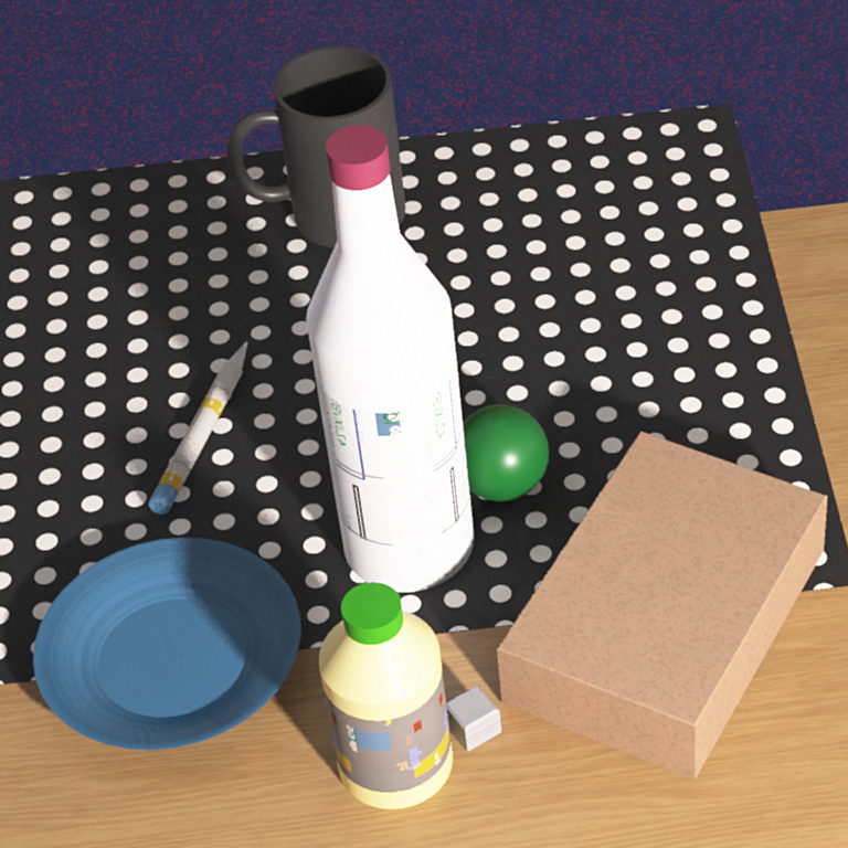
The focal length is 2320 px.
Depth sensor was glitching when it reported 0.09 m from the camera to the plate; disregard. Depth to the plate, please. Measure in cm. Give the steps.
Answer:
Physical size ≈ 14.8 cm
Endpoints: (36, 676), (298, 611)
Size in pixels = sqrt((298 - 36)^2 + (676 - 611)^2) = 270 px
Distance = focal length * physical size / size in pixels = 2320 * 14.8 / 270 = 127.2 cm
